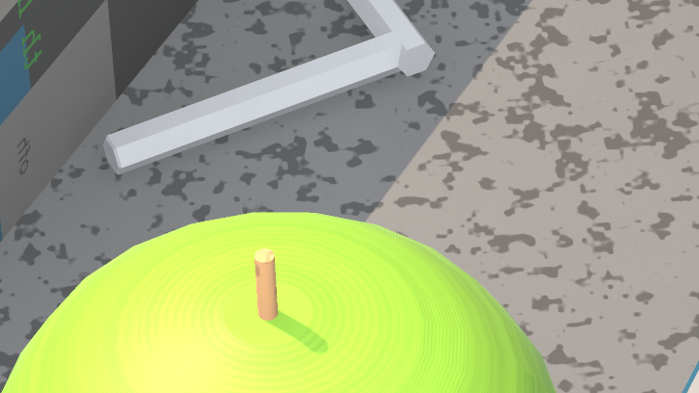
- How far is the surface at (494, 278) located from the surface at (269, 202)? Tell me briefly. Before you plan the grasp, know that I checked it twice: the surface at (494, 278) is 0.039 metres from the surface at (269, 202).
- Between the surface at (494, 278) and the surface at (269, 202), the distance is 0.039 metres.
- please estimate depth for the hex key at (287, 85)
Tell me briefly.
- The hex key at (287, 85) sits 0.844 metres from the camera.
